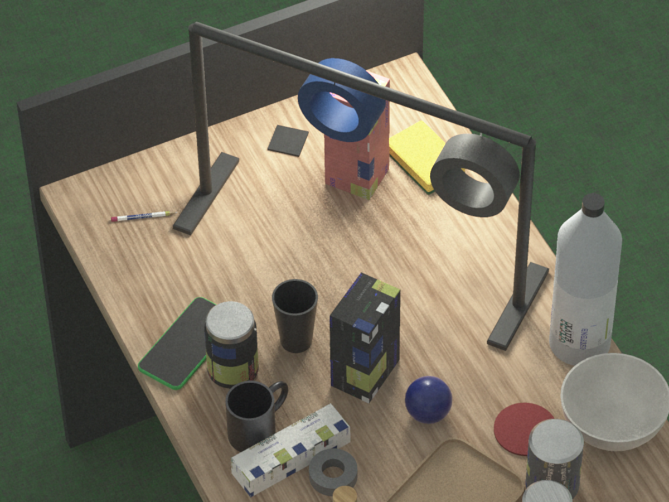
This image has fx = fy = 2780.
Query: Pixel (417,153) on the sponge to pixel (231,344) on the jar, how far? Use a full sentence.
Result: As the crow flies, pixel (417,153) on the sponge to pixel (231,344) on the jar is 0.5 m.
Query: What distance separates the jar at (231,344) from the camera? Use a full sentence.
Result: The jar at (231,344) has a depth from the camera of 3.8 m.
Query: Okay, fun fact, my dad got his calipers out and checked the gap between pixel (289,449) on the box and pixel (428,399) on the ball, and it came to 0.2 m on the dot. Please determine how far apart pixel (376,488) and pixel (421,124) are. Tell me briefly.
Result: The distance from pixel (376,488) to pixel (421,124) is 0.6 m.
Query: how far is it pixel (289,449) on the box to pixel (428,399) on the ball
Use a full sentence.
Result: Going straight from pixel (289,449) on the box to pixel (428,399) on the ball covers 0.2 m.
